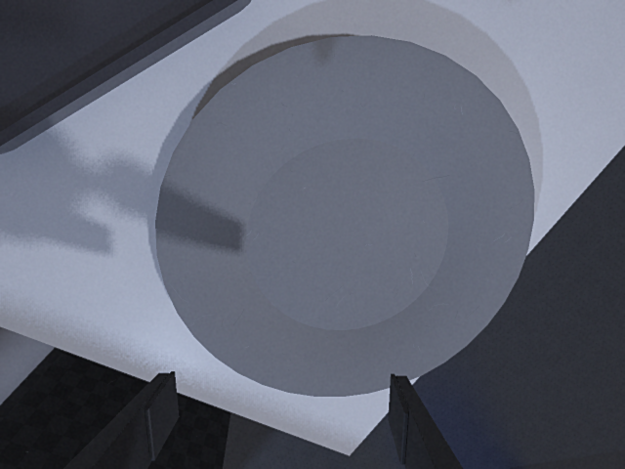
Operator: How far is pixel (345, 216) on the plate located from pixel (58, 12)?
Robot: 0.17 m
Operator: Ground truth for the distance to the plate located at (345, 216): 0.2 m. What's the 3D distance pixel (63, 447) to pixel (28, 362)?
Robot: 0.13 m
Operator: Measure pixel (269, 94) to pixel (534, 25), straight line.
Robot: 0.15 m
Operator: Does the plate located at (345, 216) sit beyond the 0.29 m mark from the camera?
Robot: no
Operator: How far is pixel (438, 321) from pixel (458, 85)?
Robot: 0.15 m
